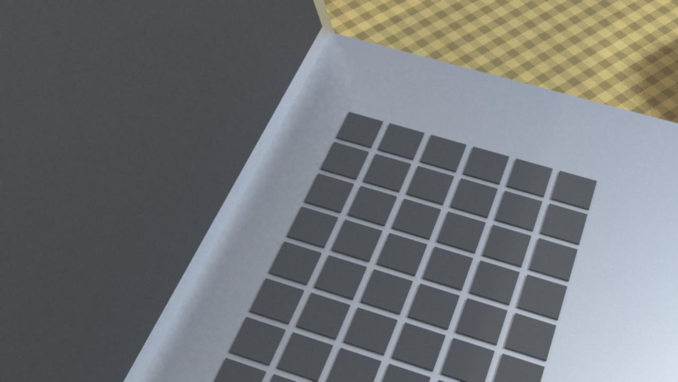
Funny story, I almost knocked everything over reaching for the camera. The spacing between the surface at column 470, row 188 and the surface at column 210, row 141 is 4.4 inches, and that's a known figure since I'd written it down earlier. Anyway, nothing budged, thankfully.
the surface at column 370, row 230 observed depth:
17.3 inches
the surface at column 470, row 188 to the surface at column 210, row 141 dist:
4.4 inches
